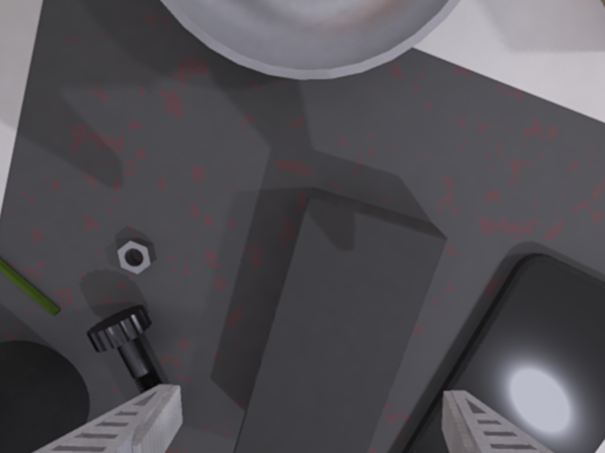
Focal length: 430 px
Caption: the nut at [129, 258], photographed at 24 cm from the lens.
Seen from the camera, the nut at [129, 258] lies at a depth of 24 cm.
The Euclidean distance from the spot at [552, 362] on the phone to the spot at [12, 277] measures 30 cm.
